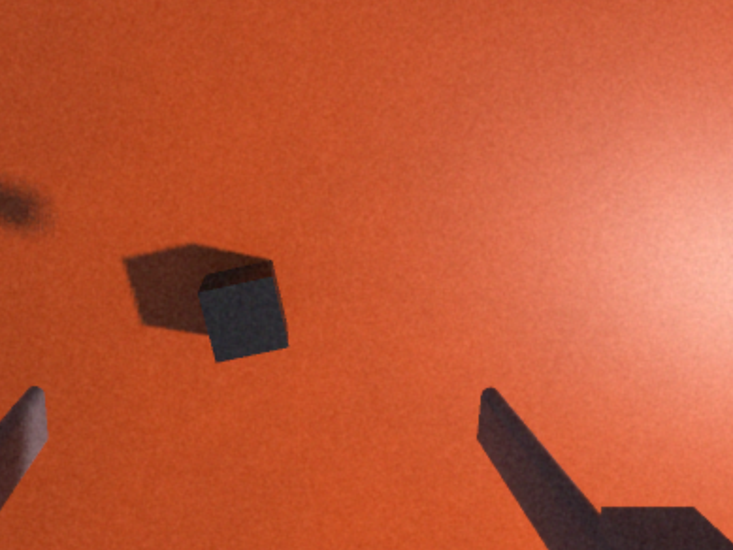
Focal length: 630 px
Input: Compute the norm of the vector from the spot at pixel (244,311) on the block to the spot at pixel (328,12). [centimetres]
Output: ~11.9 cm
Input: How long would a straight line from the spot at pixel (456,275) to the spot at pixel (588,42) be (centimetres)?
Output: ~10.4 cm
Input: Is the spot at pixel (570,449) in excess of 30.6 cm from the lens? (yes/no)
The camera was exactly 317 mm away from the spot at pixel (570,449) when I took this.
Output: Yes
